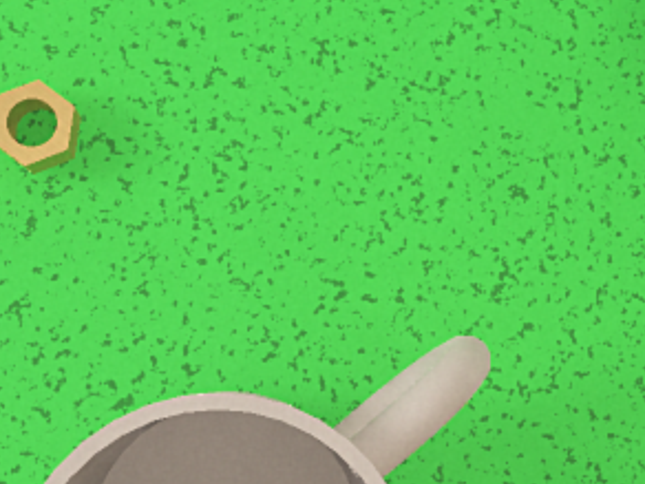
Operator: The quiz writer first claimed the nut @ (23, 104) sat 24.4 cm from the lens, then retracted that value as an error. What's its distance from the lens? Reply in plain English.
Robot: That's 25.2 cm.
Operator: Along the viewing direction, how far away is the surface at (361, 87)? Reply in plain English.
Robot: 26.6 cm or so.
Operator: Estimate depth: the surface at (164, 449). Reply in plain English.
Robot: Estimated at 24.5 cm.
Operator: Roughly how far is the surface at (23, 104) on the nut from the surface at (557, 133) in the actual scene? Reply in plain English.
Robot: The distance is about 14.1 cm.
